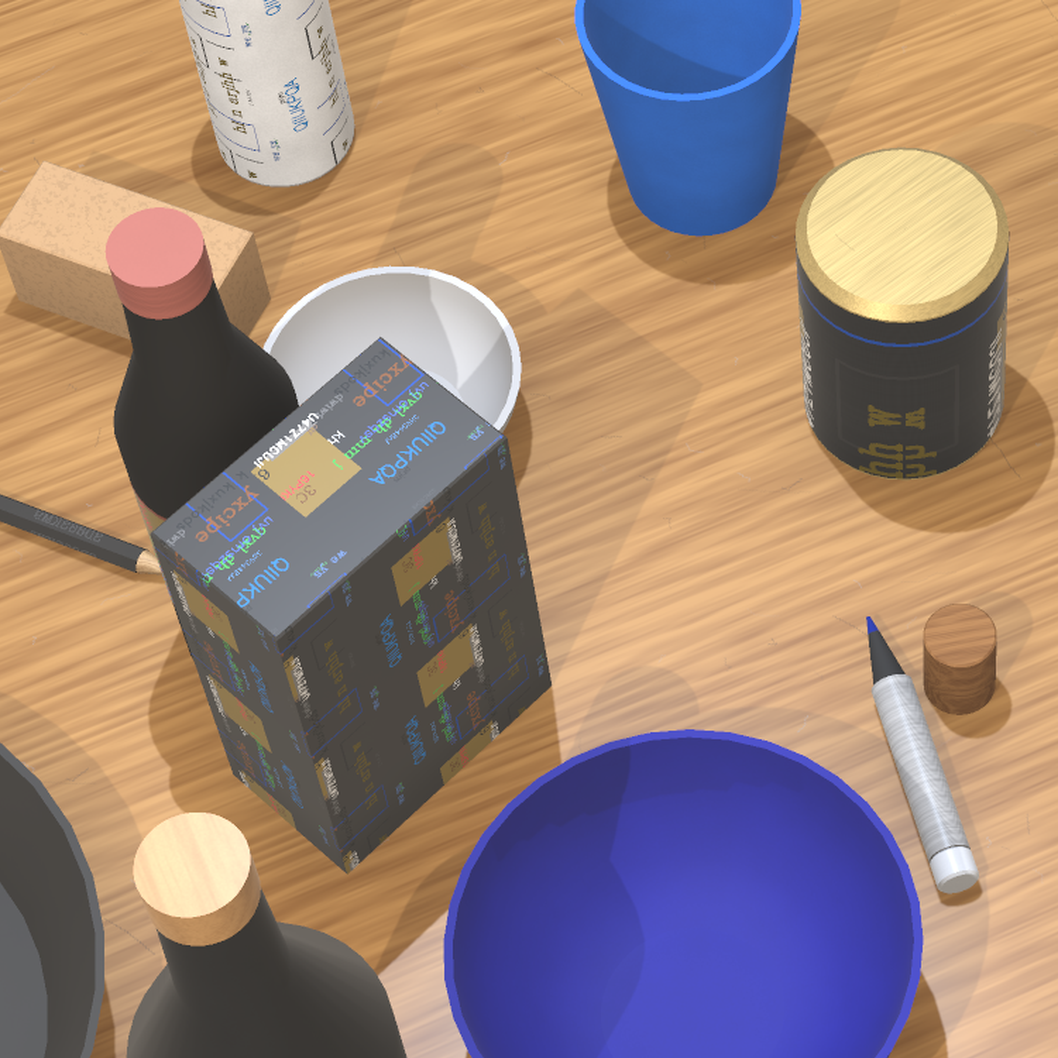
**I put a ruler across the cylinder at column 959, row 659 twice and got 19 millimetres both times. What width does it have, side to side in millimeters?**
The cylinder at column 959, row 659 measures 19 millimetres across.

